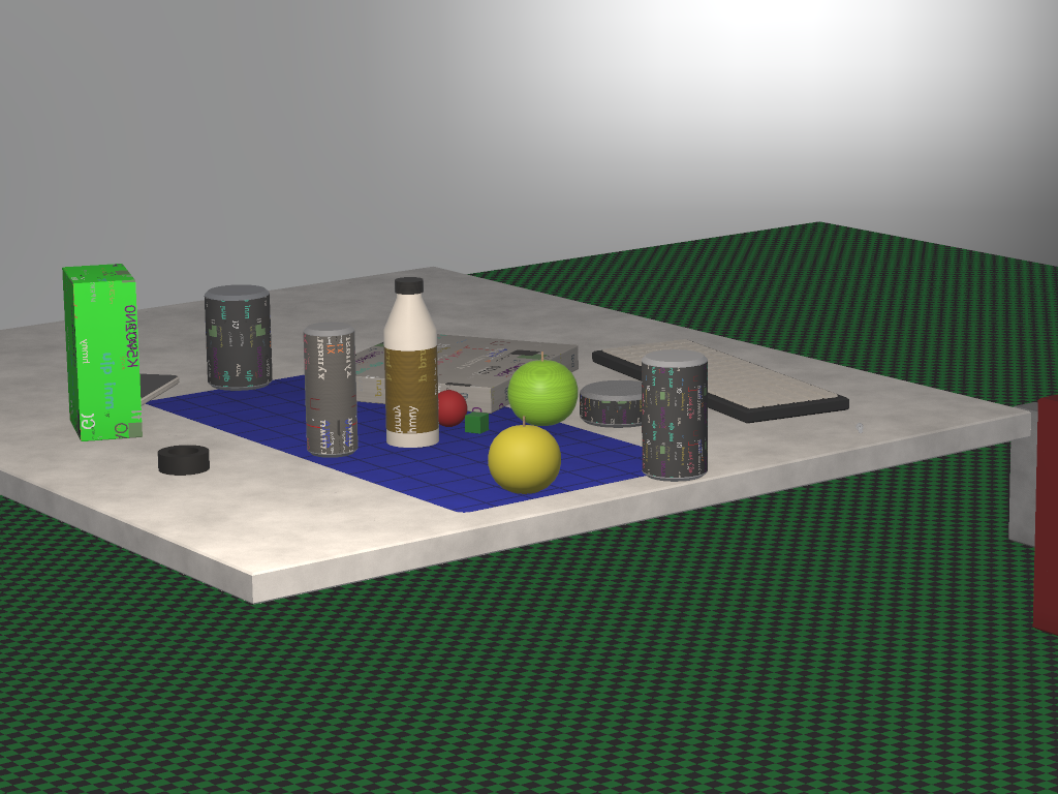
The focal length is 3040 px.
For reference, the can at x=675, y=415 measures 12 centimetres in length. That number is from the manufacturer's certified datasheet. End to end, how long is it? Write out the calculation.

Physical span = 12.0 cm (your figure)
Answer: 12.0 cm
